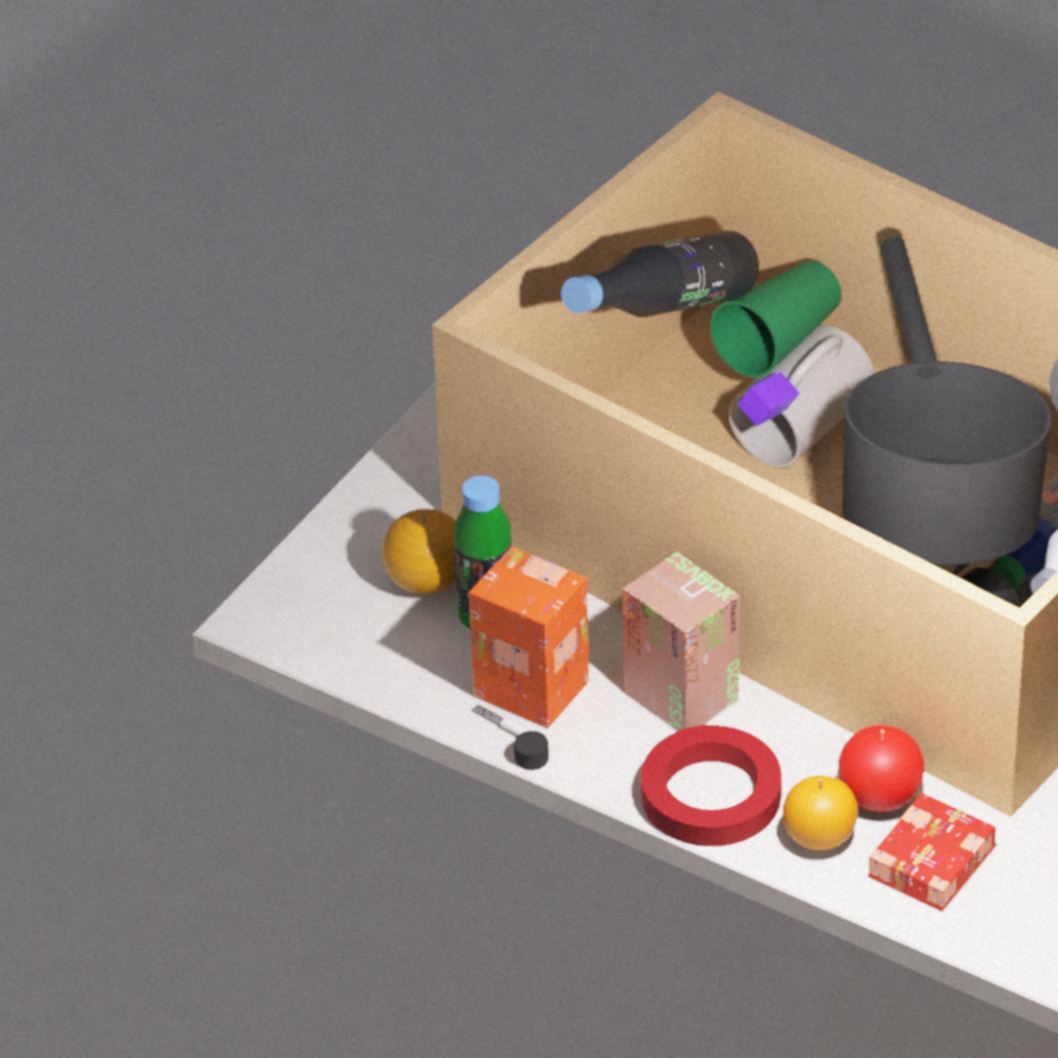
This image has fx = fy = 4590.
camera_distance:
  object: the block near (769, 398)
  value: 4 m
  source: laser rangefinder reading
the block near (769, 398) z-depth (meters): 4
